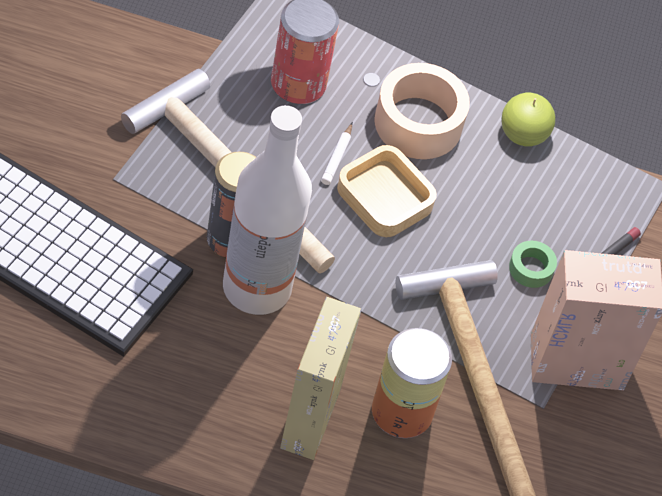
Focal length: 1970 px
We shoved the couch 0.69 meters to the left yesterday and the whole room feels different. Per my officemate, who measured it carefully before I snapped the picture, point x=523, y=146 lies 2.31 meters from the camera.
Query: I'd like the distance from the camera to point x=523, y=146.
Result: 2.31 meters
